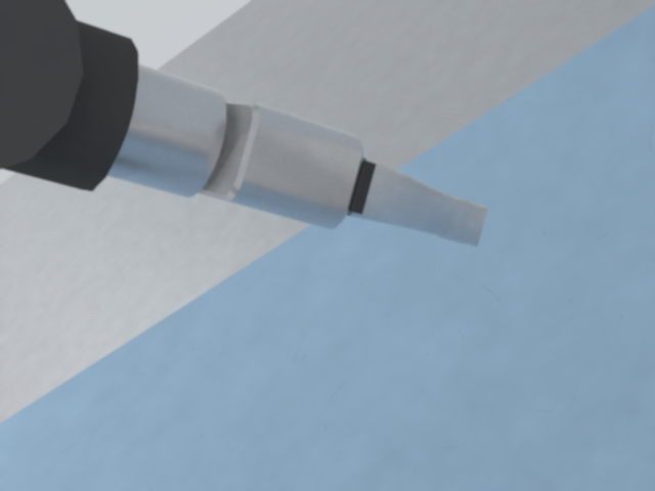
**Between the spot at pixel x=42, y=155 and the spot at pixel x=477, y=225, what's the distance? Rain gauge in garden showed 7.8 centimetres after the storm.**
21.5 centimetres or so.

